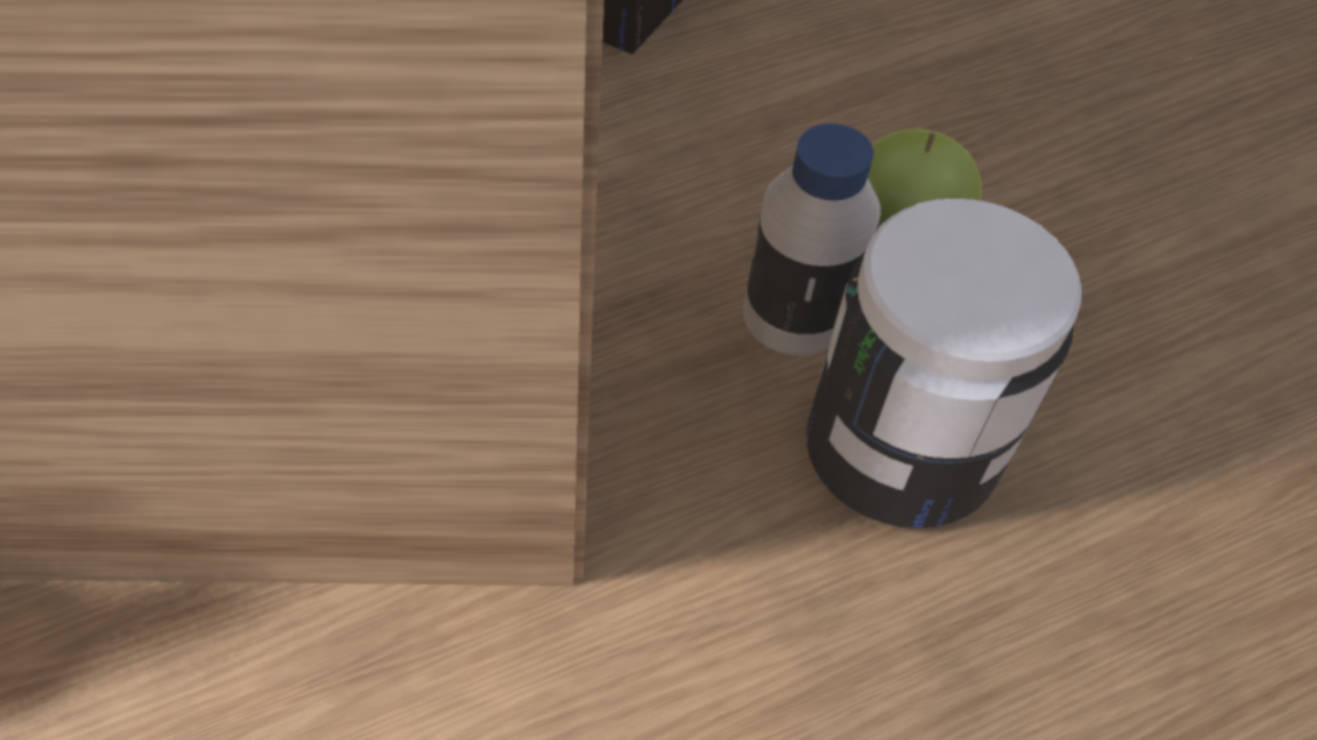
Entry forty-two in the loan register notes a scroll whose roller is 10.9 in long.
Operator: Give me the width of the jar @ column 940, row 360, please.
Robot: 3.1 in
